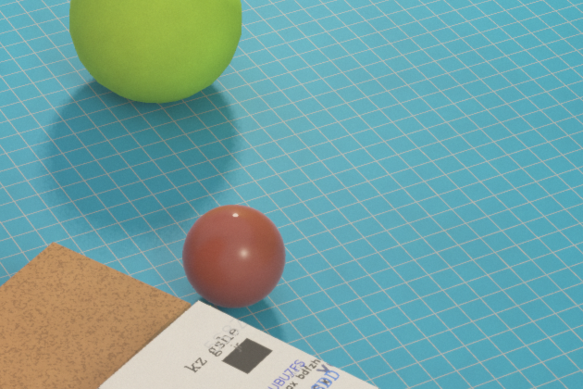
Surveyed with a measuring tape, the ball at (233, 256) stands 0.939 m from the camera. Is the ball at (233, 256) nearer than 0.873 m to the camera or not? no
